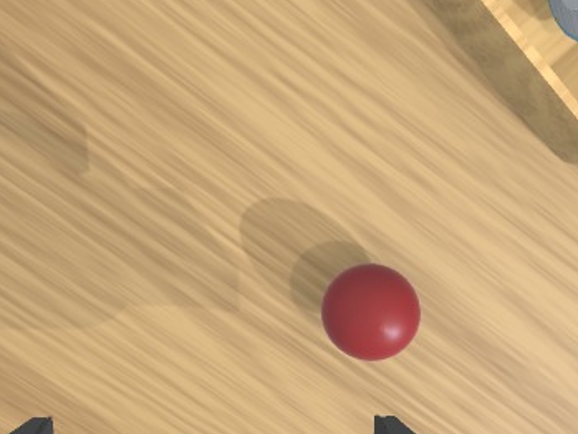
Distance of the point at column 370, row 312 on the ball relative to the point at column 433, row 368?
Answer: Approx. 2.3 inches.
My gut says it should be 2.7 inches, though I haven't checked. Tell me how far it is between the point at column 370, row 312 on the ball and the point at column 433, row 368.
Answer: Approx. 2.3 inches.
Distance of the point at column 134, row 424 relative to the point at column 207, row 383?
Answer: Approx. 1.4 inches.
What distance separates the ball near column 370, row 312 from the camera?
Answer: Approx. 7.5 inches.
